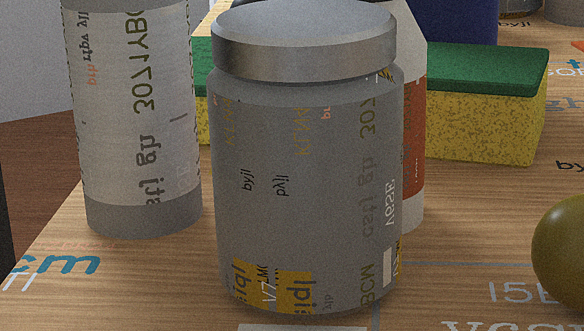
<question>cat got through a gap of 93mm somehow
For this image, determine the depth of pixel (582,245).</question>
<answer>302mm</answer>
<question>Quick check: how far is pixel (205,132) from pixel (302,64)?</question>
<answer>194mm</answer>
